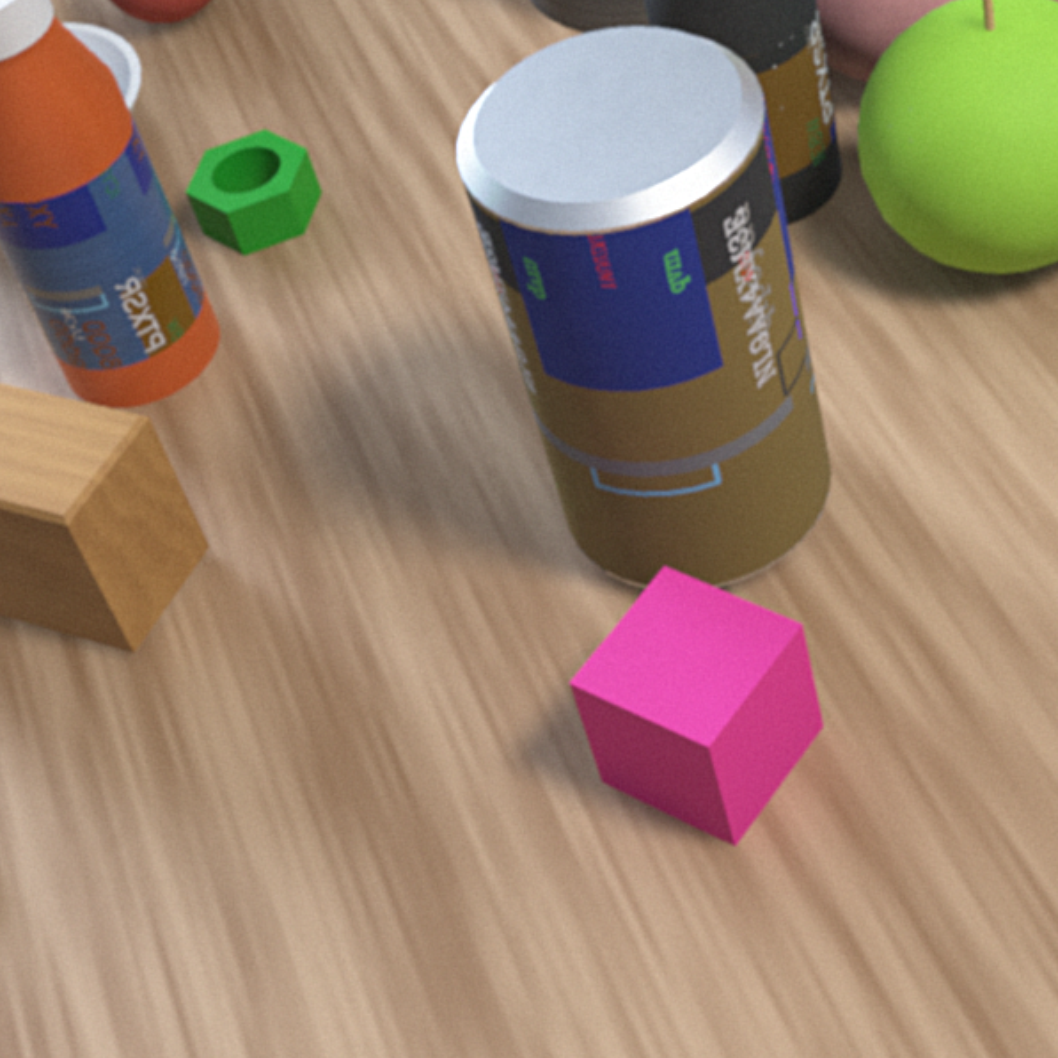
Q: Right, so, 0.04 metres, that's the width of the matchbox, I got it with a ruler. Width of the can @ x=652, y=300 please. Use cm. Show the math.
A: Depth: about 52.3 cm
Opposite edges: (515, 351), (794, 267)
Apparent size = sqrt((794 - 515)^2 + (351 - 267)^2) = 291 px
Focal length: about 2390 px
Real size = depth * apparent size / focal length = 52.3 * 291 / 2390 = 6.4 cm
